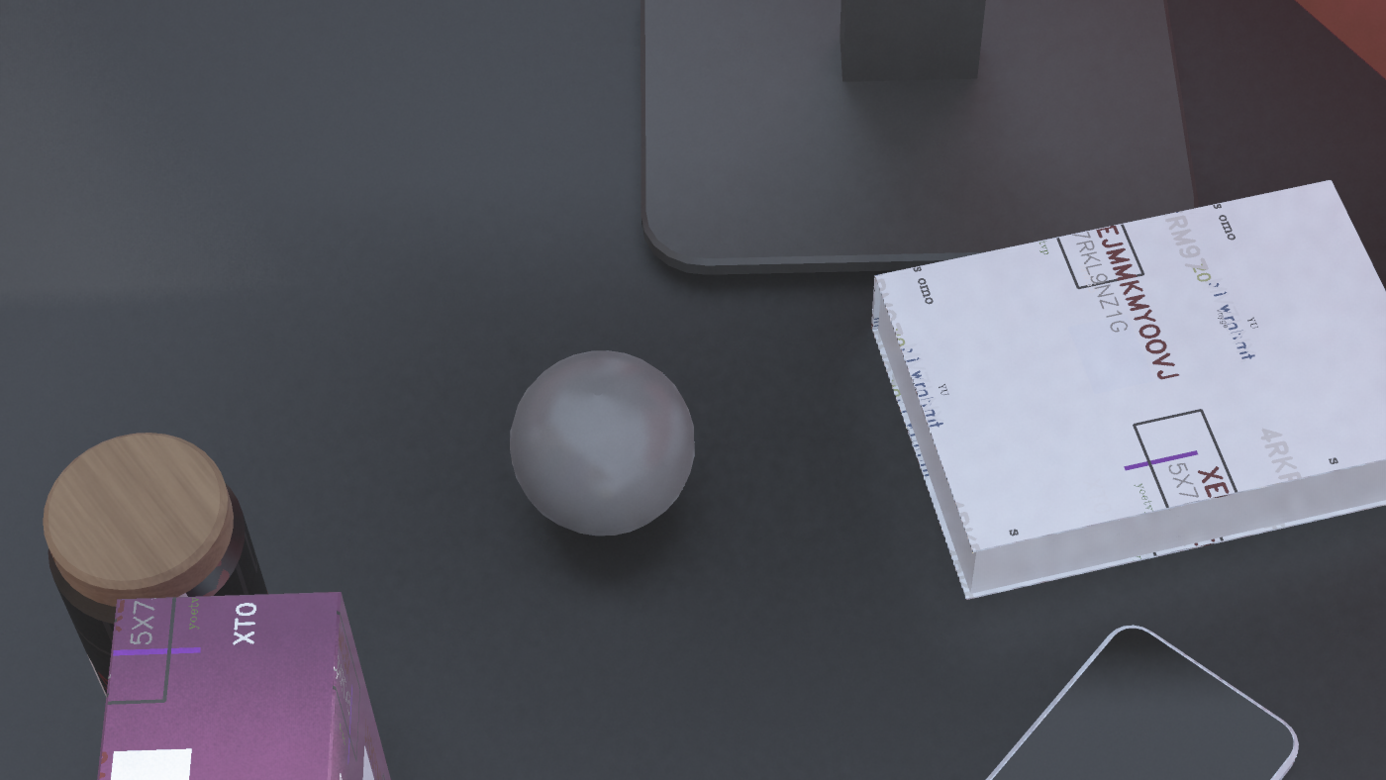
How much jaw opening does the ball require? Just about 65 mm.
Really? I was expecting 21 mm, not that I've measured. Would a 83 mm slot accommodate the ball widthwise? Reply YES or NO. YES.
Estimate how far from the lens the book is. Somewhere near 945 mm.
